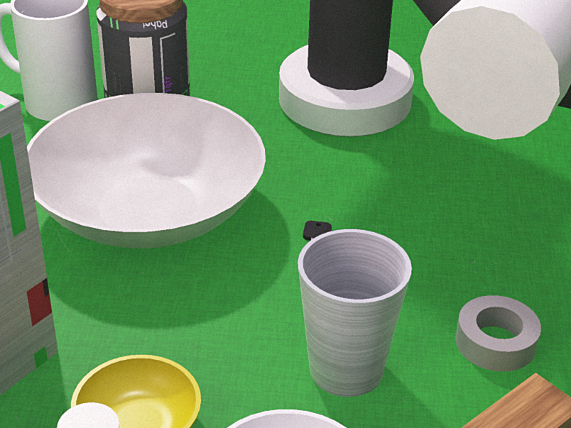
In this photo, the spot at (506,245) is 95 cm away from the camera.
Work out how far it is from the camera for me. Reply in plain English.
I'll go with the given 95 cm.
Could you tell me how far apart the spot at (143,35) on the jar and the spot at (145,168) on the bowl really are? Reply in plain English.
It comes to 12.6 cm.
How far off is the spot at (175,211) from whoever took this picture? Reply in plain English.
The depth is 97.1 cm.
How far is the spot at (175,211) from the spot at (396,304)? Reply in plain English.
29 cm
